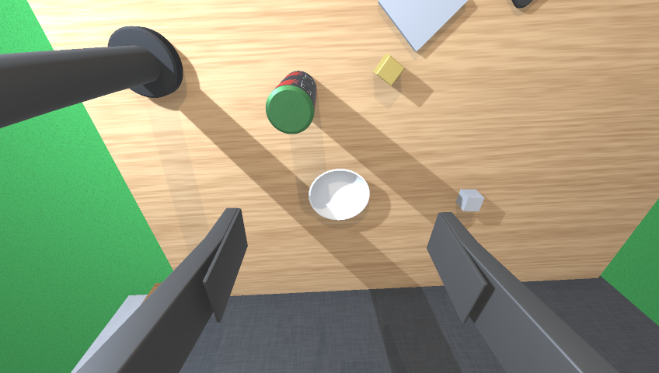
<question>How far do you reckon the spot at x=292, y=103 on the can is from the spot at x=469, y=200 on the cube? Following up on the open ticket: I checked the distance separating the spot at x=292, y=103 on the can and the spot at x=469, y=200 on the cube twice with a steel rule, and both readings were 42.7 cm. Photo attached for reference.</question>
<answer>42.7 cm</answer>
